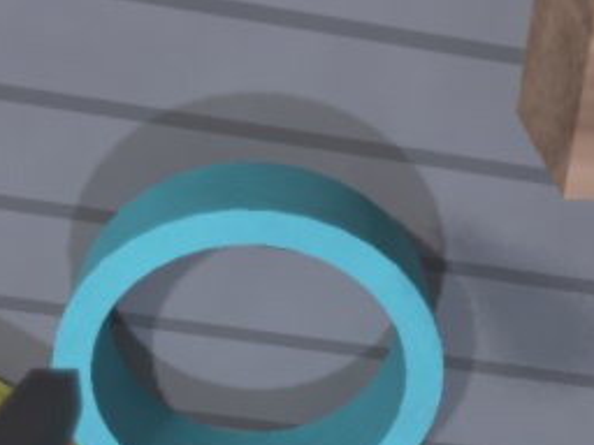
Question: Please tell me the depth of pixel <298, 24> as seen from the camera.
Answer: 8.2 inches

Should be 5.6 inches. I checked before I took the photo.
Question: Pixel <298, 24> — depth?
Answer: 5.6 inches

